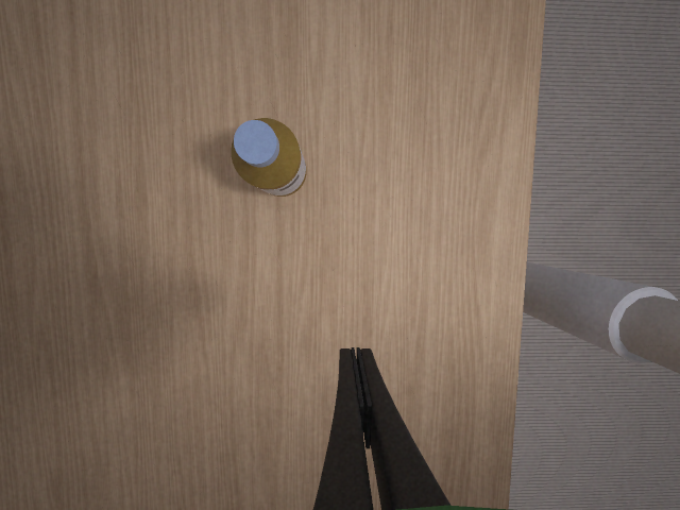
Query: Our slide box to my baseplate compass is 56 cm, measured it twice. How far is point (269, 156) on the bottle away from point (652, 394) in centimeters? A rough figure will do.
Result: about 197 cm
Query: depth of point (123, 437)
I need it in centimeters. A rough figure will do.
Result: about 35 cm
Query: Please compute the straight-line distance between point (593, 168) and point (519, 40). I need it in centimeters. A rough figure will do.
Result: about 124 cm
